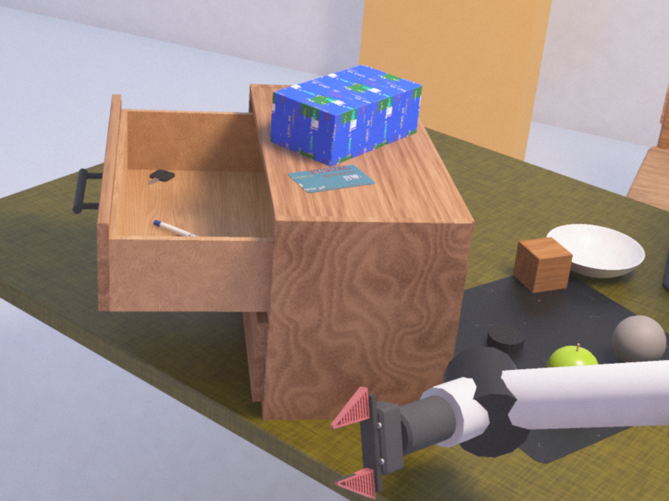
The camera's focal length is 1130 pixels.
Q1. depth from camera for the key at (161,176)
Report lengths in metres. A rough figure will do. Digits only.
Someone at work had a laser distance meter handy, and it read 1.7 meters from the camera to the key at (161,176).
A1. 1.7

